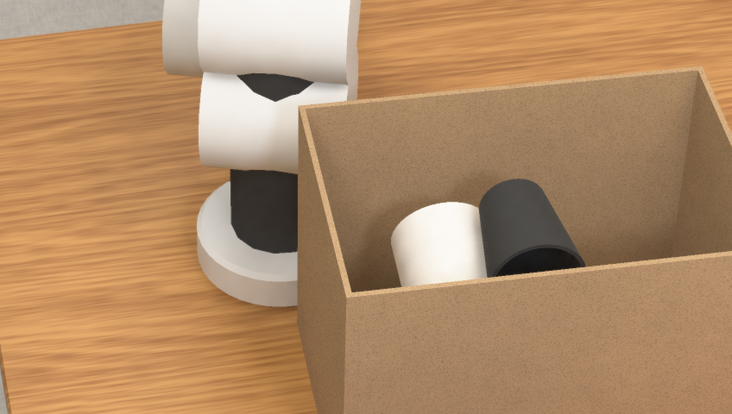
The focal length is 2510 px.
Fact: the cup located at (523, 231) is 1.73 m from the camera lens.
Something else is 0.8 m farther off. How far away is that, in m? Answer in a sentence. That comes to 2.53 m.
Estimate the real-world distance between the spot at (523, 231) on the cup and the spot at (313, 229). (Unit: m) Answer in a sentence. It comes to 0.16 m.
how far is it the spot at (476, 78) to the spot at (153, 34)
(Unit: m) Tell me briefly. Straight line: 0.29 m.
